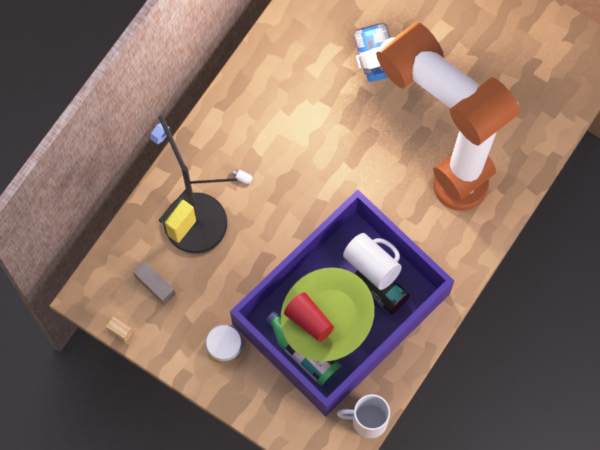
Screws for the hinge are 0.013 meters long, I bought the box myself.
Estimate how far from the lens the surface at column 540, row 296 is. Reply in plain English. Roughly 4.49 meters.
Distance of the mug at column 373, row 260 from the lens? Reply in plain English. Approximately 3.73 meters.
